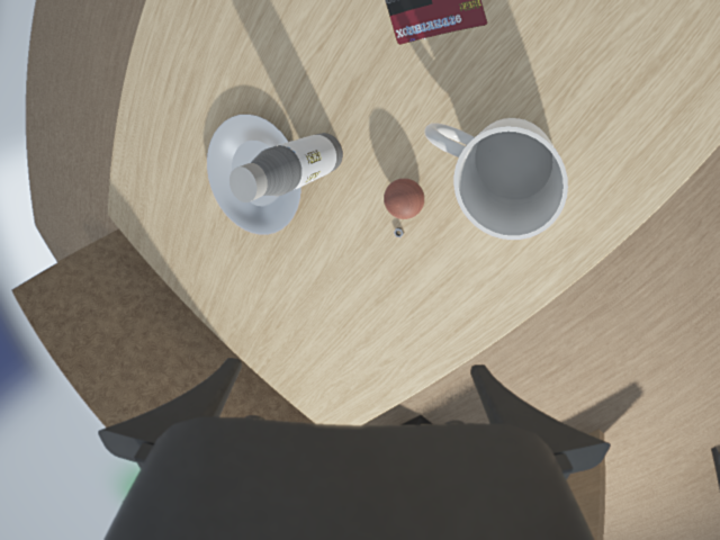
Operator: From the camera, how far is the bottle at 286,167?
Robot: 282 millimeters.
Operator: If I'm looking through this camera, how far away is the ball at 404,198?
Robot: 314 millimeters.
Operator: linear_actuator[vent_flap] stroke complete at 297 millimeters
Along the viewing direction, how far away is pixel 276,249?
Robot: 464 millimeters.
